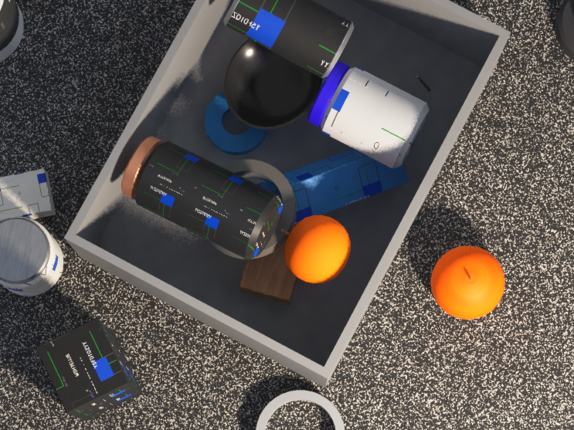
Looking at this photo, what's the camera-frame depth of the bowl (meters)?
2.28

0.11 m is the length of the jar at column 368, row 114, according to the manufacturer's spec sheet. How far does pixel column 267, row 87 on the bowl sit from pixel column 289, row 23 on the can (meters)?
0.16

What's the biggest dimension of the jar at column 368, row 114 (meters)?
0.11

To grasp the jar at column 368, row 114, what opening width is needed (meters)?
0.08

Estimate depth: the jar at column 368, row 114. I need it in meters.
2.16

